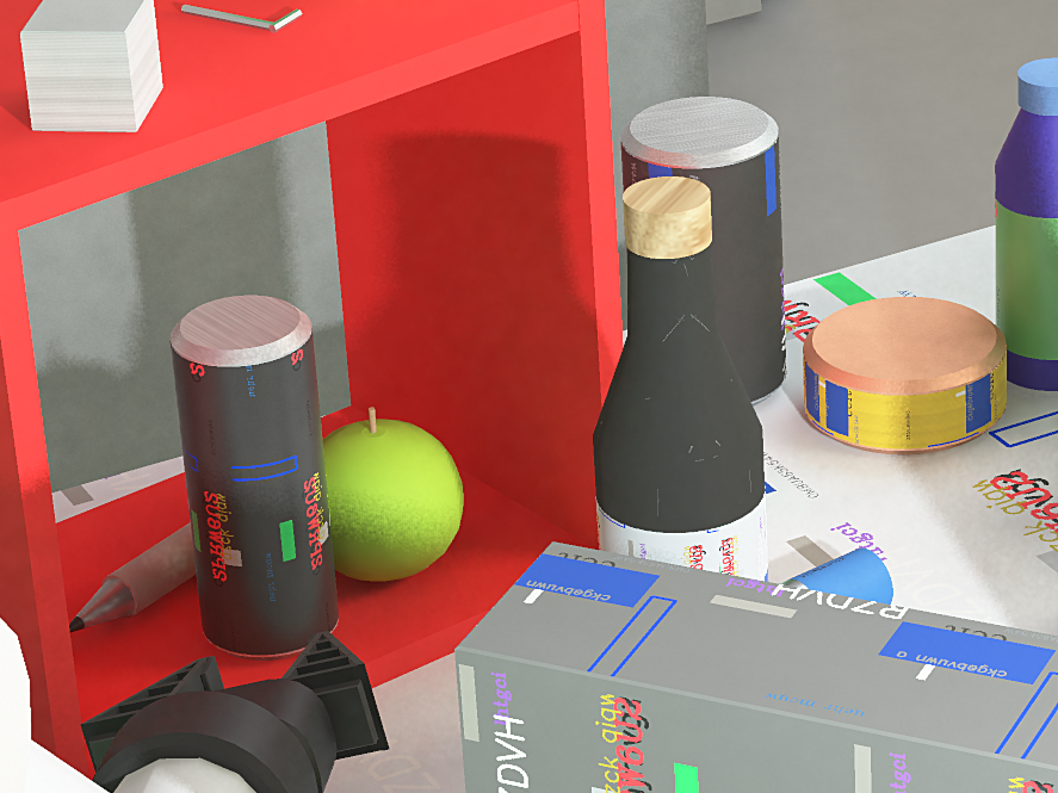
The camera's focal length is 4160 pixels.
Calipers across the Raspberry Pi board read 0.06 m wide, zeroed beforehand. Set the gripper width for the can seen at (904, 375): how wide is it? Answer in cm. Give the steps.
Depth ≈ 173.2 cm
Endpoints: (803, 375), (1006, 375)
Size in pixels = 1006 − 803 = 203 px
Actual size = depth × size in pixels ÷ focal length = 173.2 × 203 ÷ 4160 = 8.5 cm
